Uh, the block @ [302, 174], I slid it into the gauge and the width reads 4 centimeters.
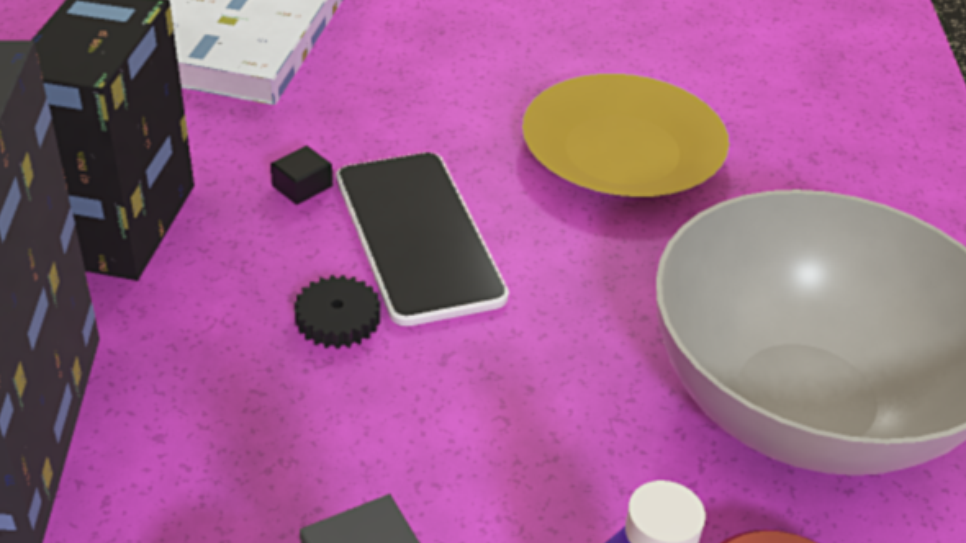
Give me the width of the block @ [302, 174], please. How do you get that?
Real span = 4.0 cm (as stated)
So the width is 4.0 cm.
